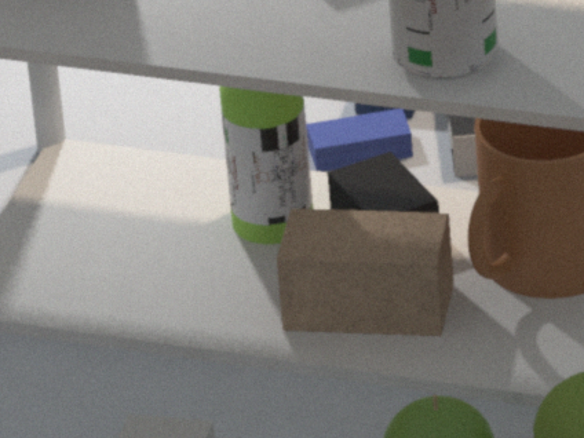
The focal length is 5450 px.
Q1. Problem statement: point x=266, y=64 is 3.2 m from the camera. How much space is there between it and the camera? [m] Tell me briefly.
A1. The camera depth at point x=266, y=64 is 3.2 m.

